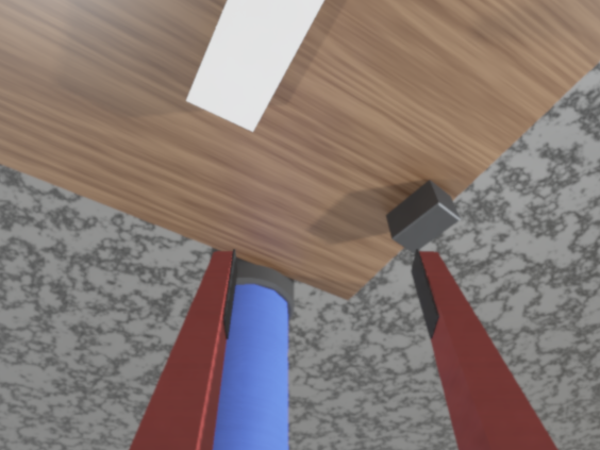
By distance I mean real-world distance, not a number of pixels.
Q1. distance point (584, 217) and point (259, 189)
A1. 143.6 cm

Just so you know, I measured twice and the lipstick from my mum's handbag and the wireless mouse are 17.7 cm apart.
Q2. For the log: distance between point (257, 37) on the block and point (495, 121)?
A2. 18.3 cm

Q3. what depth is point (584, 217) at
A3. 142.8 cm

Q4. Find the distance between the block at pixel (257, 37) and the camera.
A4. 24.2 cm

